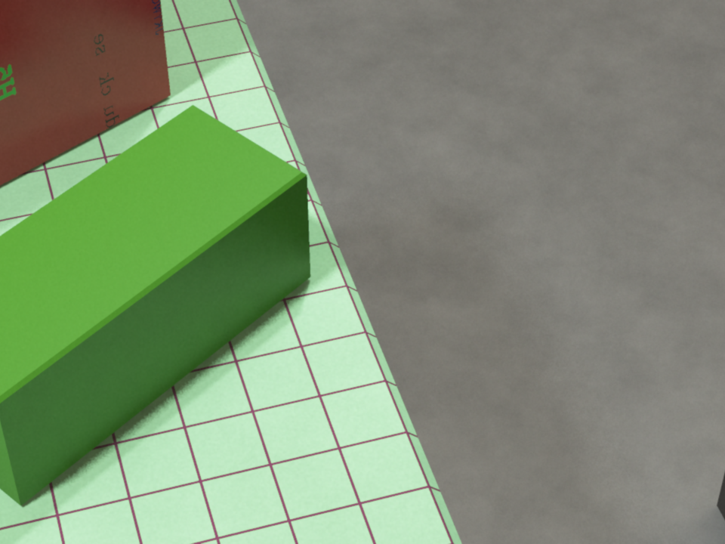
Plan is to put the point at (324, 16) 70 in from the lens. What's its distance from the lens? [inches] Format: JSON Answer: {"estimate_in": 58.5}
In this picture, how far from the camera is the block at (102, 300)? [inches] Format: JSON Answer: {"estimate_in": 11.2}
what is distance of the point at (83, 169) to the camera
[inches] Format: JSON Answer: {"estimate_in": 13.7}
